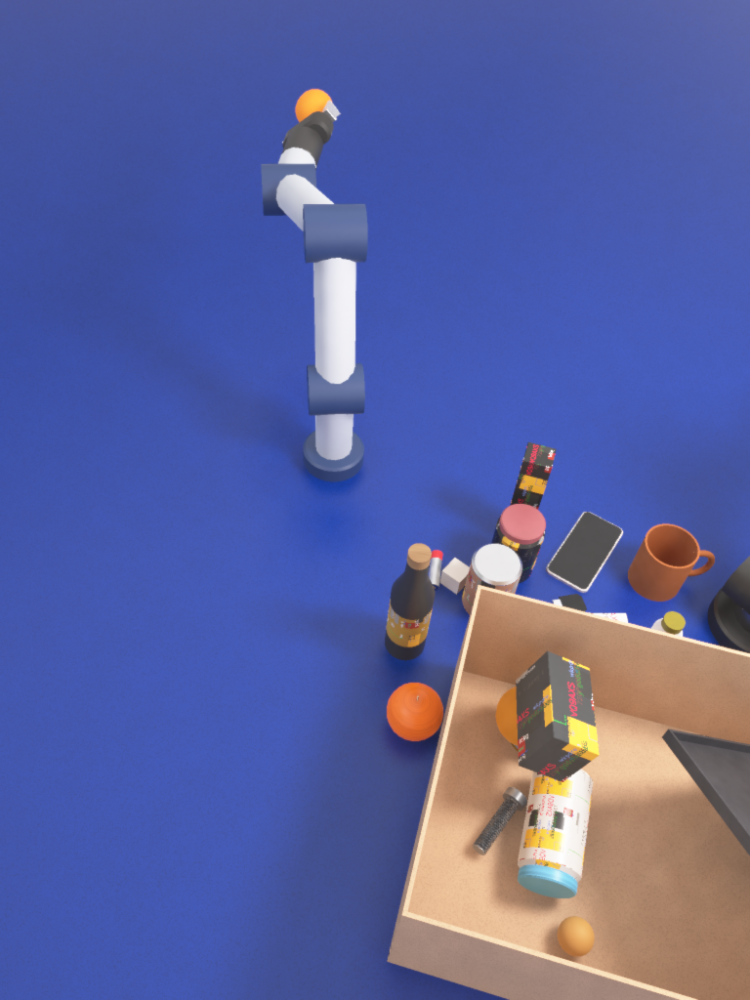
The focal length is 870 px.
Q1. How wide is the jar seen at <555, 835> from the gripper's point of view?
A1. 7.5 cm

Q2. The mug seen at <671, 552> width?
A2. 12.1 cm

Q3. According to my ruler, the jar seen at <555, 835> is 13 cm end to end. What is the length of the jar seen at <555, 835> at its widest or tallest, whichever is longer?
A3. 13 cm

